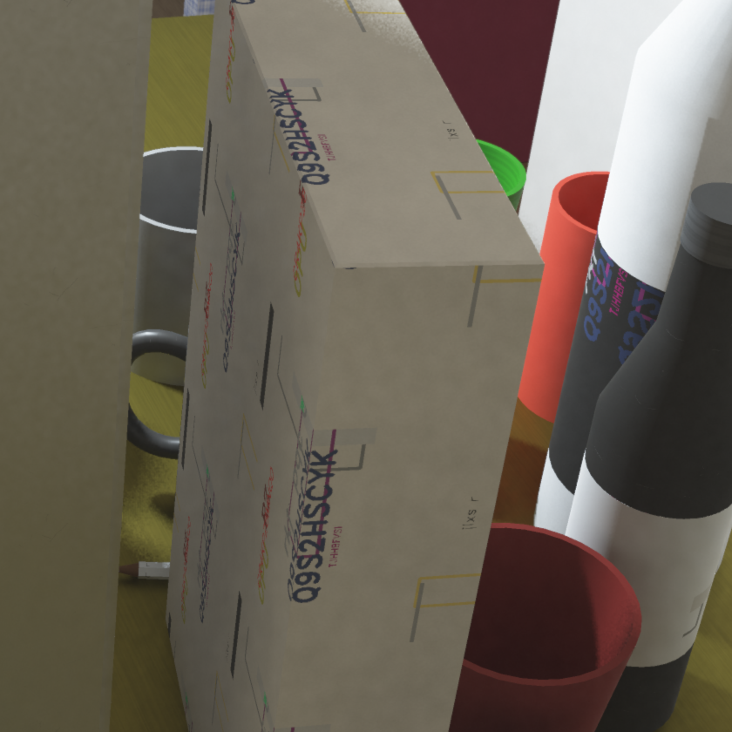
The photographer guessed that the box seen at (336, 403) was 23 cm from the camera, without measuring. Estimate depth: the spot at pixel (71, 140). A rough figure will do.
45 cm

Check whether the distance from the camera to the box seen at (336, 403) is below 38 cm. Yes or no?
no

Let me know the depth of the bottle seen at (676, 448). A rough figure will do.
67 cm

